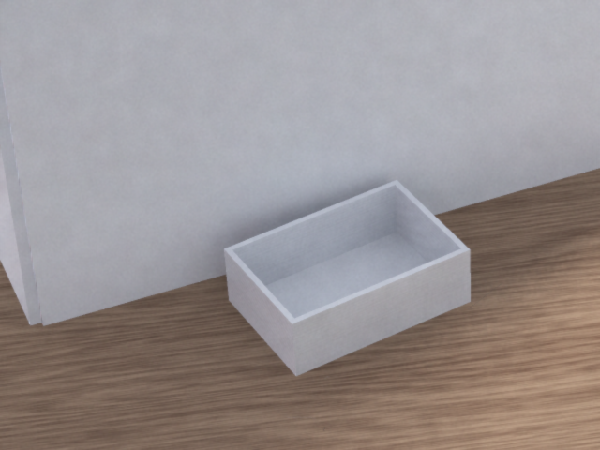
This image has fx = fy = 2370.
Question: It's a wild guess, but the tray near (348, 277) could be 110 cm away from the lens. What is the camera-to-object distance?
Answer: roughly 136 cm

